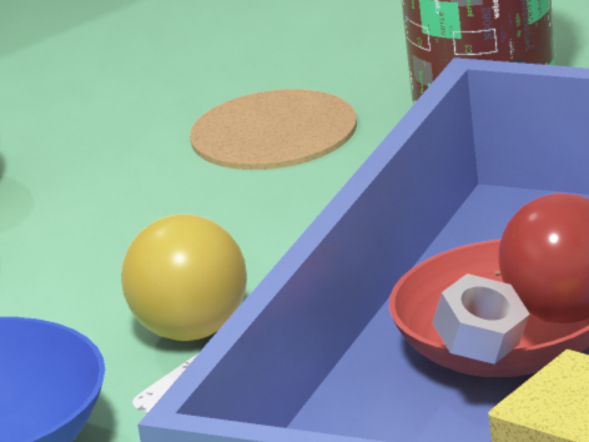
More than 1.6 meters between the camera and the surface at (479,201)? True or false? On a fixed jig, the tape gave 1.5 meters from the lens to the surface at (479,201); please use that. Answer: false
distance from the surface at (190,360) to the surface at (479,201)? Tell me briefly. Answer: Measured in 3D, the distance from the surface at (190,360) to the surface at (479,201) is 0.2 meters.
